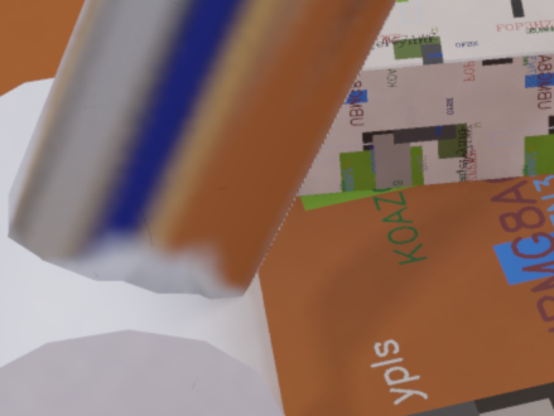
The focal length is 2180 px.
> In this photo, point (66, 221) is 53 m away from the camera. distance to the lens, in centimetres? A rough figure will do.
I think there's been a mix-up: it looks like 53 cm, not 53 m.
